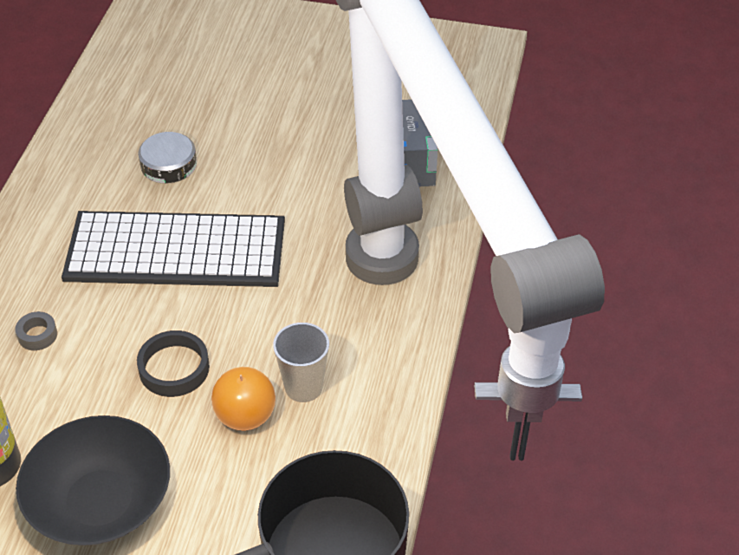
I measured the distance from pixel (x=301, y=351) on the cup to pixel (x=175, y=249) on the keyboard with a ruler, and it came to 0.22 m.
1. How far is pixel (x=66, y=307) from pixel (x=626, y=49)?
1.85 m
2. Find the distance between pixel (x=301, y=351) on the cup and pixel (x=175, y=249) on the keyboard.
0.22 m
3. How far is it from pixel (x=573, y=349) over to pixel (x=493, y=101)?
0.81 m
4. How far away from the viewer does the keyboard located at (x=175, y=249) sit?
1.44 m
